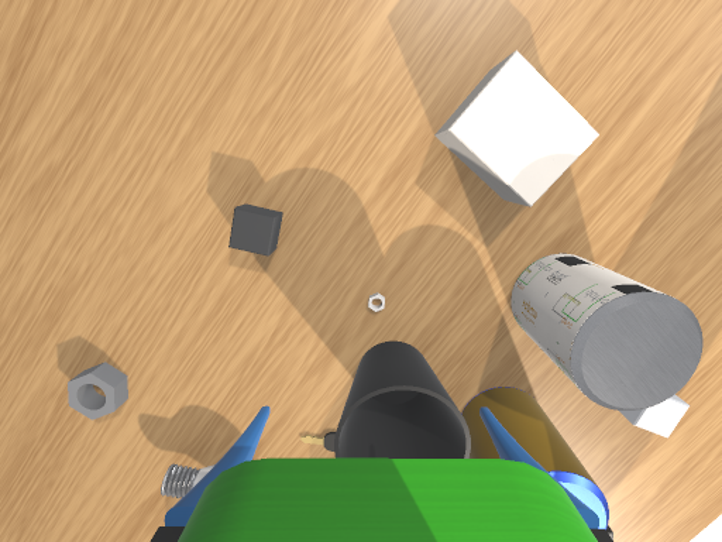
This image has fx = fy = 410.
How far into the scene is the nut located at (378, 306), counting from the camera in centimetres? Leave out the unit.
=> 33.9
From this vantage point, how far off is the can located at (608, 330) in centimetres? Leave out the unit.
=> 22.9
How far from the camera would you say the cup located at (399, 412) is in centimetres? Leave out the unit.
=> 35.1
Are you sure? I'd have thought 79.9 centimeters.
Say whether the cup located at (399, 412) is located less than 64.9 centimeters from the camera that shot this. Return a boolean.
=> True
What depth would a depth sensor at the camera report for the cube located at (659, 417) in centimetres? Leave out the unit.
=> 32.9
